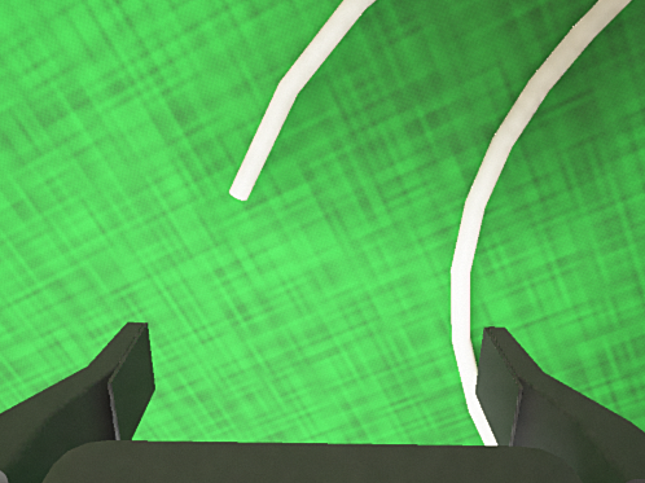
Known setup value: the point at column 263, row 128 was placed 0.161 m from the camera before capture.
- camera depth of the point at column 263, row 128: 0.161 m
